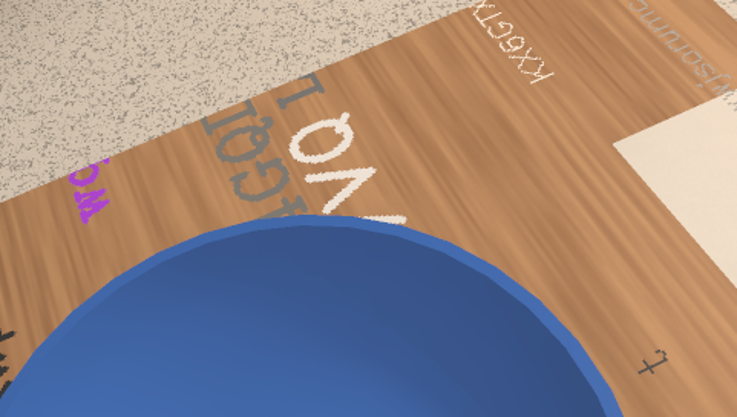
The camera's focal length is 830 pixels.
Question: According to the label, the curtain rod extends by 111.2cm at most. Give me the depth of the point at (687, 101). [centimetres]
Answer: 23.9

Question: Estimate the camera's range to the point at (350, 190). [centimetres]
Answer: 23.2

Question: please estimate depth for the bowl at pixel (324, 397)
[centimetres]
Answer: 19.3

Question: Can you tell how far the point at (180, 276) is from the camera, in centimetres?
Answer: 18.9

